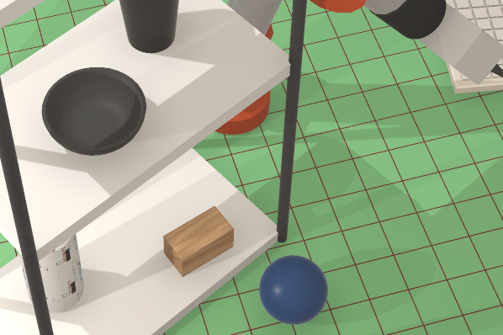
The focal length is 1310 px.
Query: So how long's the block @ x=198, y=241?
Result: 0.076m
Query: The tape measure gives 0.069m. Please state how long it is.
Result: 0.069m
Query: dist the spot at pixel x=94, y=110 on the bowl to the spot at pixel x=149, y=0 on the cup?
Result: 0.103m
